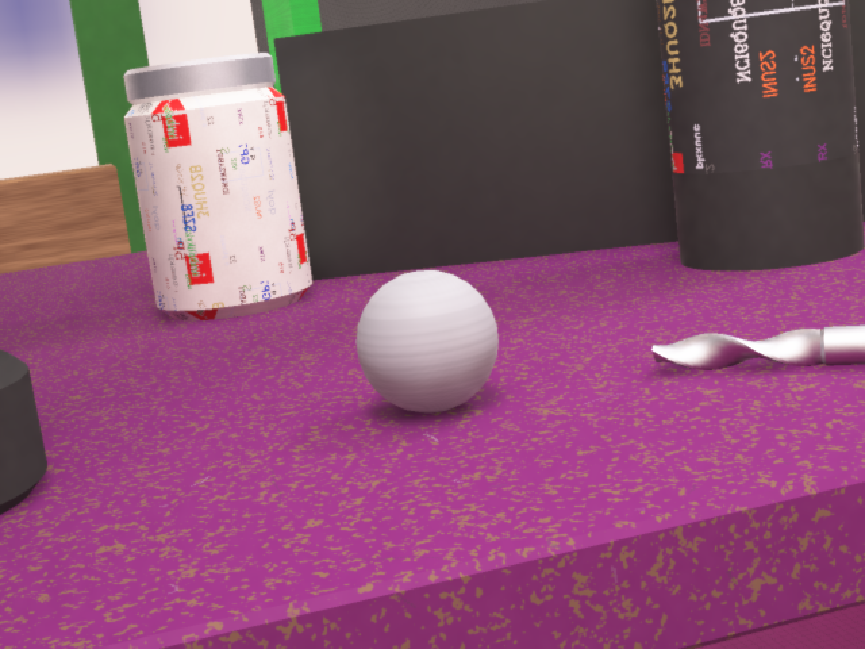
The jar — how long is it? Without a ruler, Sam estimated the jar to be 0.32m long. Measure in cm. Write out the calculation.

Depth ≈ 55.0 cm
Edge pixels: (197, 60), (235, 315)
Span in the image = √((235 - 197)² + (315 - 60)²) = 258 px
Focal length ≈ 1280 px
True span = depth × span in the image / focal length = 55.0 × 258 / 1280 = 11.1 cm
